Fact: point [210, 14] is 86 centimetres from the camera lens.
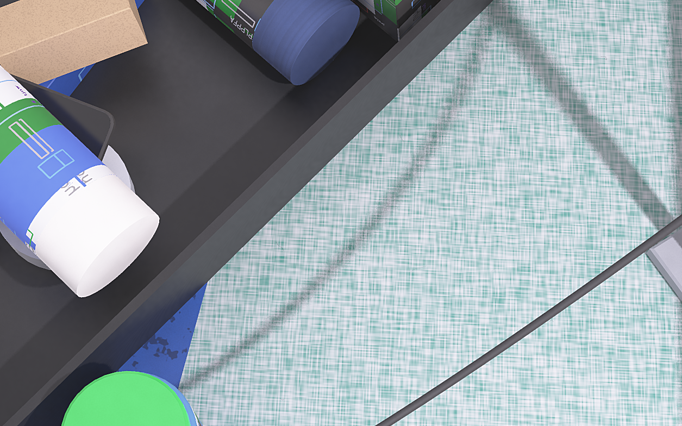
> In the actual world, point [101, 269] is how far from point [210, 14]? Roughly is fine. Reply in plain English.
It comes to 22 centimetres.
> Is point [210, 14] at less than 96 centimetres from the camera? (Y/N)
Y
